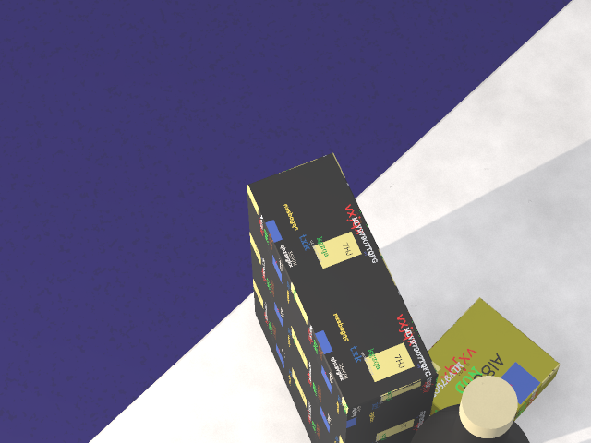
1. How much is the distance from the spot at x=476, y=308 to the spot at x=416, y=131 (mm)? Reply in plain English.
855mm or so.
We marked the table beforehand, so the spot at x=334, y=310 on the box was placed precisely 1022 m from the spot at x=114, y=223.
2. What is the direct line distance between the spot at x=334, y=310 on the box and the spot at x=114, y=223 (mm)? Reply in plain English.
It looks closer to 1022mm, so I'd double-check that 1022 m.
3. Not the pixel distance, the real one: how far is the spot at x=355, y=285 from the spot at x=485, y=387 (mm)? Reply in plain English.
Straight line: 140mm.
